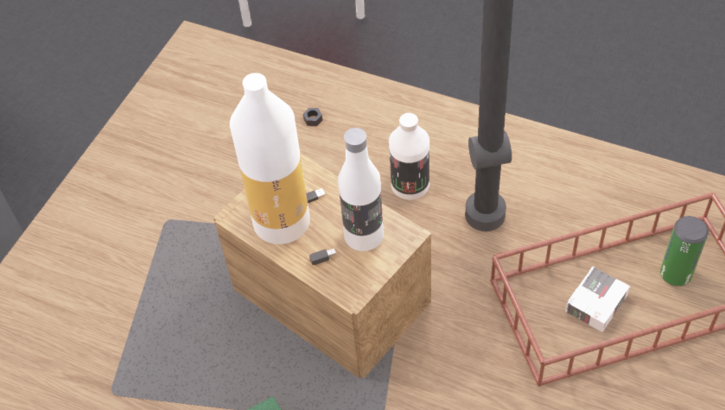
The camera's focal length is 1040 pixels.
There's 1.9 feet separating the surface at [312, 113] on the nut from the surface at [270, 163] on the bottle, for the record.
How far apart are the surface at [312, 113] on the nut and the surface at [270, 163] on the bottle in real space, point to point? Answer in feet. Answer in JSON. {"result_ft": 1.9}
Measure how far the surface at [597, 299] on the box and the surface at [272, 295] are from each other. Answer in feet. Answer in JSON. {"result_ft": 1.7}
